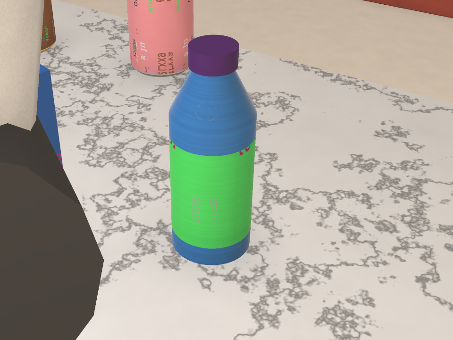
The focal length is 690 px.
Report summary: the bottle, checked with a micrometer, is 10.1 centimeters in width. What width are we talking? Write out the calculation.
Actual size: about 10.1 cm (from the question)
There's nothing to calculate: the width is 10.1 cm.
